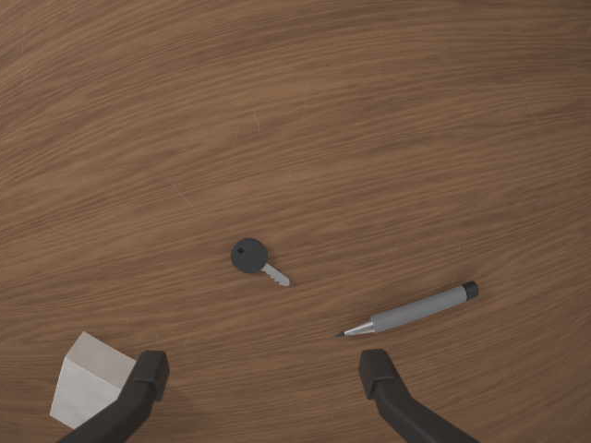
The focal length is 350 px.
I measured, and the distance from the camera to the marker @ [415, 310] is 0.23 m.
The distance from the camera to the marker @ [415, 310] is 0.23 m.
